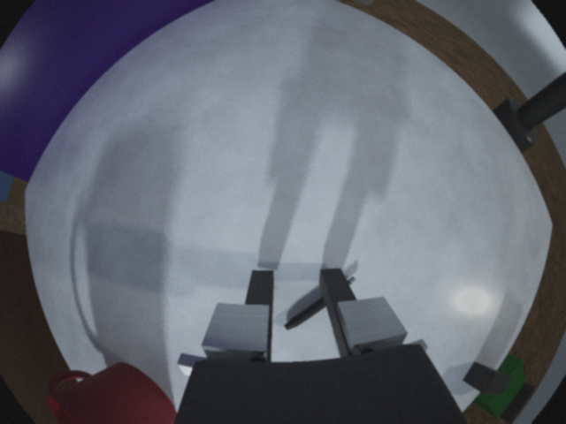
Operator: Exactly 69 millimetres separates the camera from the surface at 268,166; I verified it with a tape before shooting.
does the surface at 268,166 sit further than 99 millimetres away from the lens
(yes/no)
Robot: no
